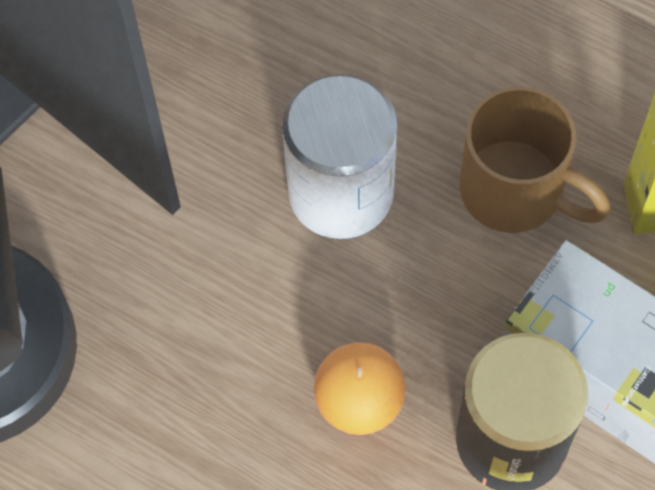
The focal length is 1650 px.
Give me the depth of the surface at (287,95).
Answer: That's 119.6 centimeters.
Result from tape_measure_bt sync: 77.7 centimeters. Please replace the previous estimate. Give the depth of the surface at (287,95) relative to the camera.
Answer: You said it's 77.7 centimeters.
